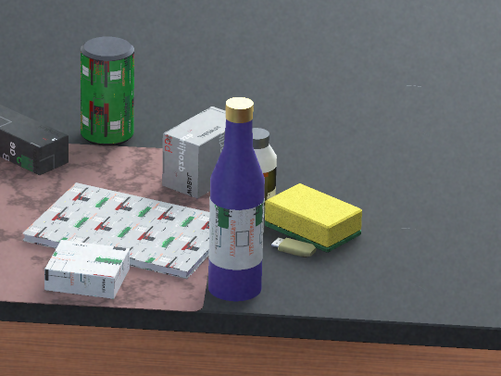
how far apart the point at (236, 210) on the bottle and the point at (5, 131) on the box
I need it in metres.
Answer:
around 0.44 m
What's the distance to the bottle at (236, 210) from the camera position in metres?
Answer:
around 3.17 m
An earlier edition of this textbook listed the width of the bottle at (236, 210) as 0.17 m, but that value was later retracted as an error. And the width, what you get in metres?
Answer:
around 0.06 m
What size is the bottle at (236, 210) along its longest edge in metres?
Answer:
around 0.24 m
